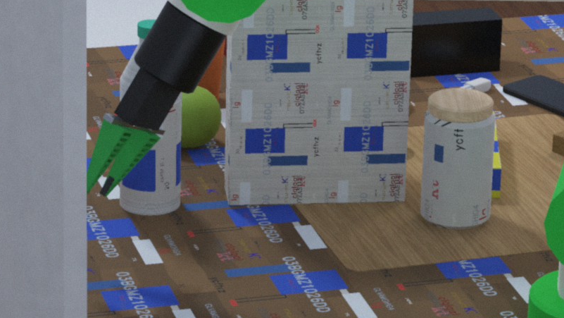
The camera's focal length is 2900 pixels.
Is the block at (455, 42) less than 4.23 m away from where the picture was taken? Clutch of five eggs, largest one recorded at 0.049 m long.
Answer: Yes.
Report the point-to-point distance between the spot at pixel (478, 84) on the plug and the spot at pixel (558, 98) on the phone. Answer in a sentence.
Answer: It's about 0.1 m.
